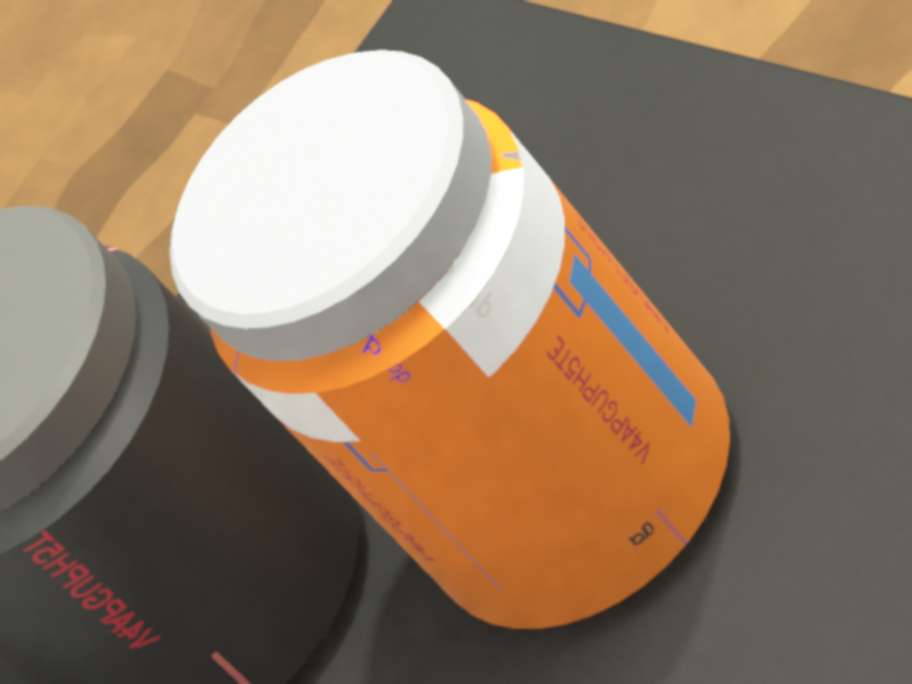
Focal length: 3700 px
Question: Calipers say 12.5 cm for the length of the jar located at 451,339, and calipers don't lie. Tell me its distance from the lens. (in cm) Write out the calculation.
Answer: Actual span: about 12.5 cm (as stated)
Edge pixels: (246, 110), (658, 573)
Span in pixels = sqrt((658 - 246)^2 + (573 - 110)^2) = 620 px
Depth = focal length * actual span / span in pixels = 3700 * 12.5 / 620 = 74.6 cm
